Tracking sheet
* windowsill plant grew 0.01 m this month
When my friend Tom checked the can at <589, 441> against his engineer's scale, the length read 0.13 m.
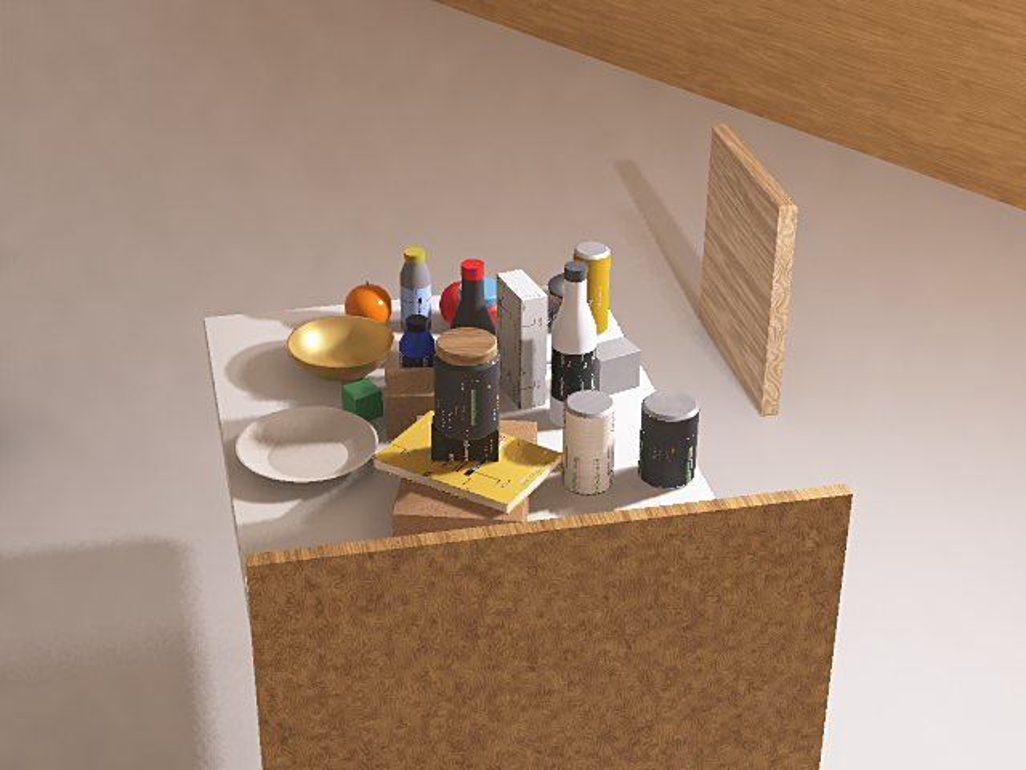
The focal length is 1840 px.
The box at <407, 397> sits 2.37 m from the camera.
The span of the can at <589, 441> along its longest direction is 0.13 m.
